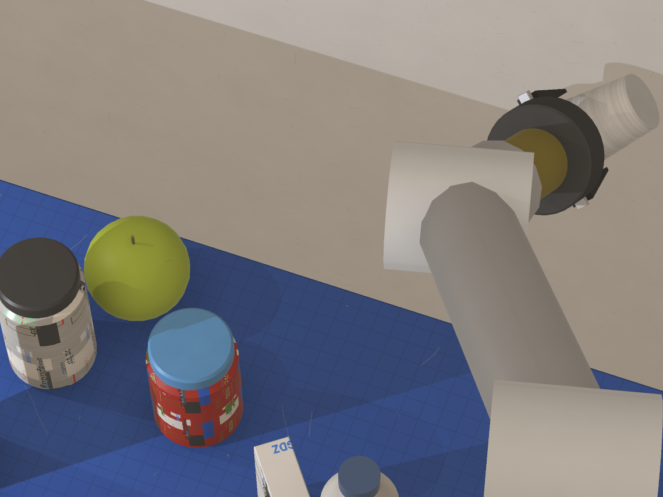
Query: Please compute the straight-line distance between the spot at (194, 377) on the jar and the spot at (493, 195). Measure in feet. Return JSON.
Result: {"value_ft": 1}
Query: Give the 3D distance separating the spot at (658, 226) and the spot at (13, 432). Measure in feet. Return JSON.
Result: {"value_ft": 2.4}
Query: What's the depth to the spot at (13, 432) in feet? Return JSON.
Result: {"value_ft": 6.9}
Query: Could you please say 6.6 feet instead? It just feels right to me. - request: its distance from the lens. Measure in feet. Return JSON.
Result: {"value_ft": 6.9}
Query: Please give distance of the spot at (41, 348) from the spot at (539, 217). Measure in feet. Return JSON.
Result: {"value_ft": 2.3}
